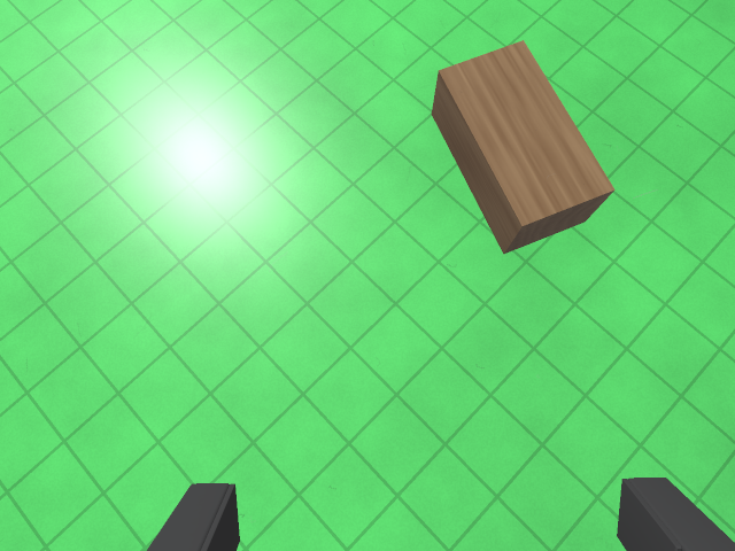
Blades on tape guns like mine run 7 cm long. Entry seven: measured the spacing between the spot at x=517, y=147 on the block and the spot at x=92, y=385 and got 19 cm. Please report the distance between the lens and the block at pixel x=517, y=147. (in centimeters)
The depth is 20.1 cm.

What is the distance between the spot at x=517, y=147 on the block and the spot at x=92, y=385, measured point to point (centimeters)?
19 cm

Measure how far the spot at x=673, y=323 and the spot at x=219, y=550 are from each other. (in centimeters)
It comes to 19.6 cm.

